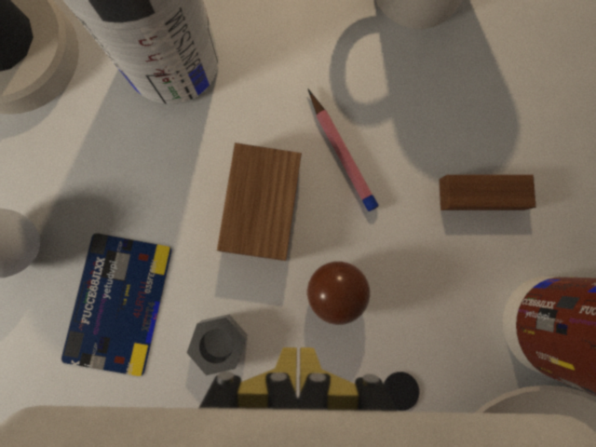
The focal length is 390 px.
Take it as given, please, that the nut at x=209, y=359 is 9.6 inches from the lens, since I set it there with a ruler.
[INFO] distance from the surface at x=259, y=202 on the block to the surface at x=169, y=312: 3.8 inches.
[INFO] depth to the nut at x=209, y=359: 9.6 inches.
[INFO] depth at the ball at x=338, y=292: 8.9 inches.
